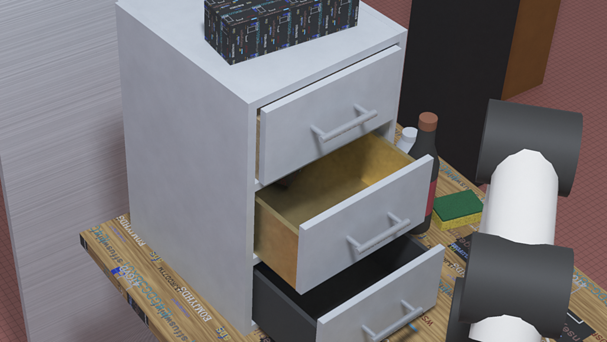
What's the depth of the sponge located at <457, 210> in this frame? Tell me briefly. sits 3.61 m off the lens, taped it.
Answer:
Relative to the camera, the sponge located at <457, 210> sits at a depth of 3.61 m.
